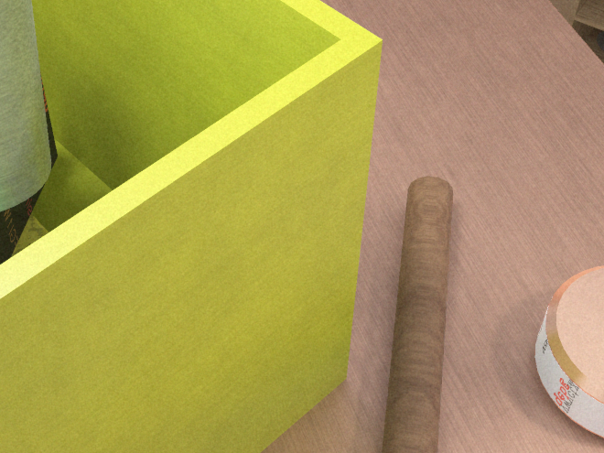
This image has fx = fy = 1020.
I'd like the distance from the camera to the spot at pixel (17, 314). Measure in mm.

about 282 mm

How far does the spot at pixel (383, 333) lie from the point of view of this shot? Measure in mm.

about 531 mm

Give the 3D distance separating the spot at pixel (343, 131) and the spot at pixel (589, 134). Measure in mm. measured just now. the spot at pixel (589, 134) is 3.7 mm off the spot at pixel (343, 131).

Roughly 308 mm. The 3.7 mm figure must have the wrong number or unit.

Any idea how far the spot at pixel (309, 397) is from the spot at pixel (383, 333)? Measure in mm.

about 61 mm

